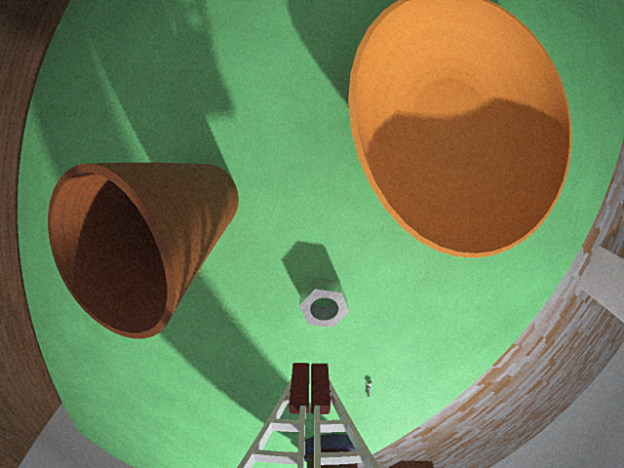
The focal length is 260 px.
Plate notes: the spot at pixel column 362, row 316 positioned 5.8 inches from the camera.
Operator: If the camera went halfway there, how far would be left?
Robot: 2.9 inches
